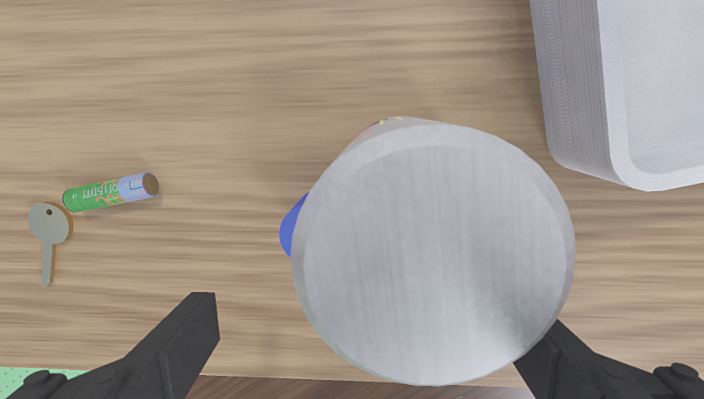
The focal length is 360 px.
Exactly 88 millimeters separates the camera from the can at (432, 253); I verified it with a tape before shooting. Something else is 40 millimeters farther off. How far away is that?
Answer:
128 millimeters
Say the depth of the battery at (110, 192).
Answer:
roughly 220 millimeters
